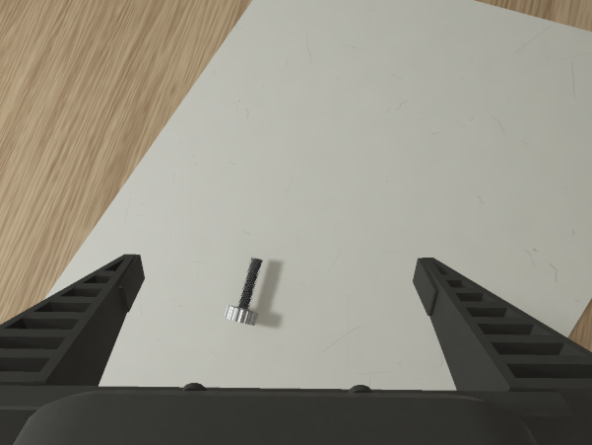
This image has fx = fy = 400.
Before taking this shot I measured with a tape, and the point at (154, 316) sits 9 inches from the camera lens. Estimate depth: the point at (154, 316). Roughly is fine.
9 inches.
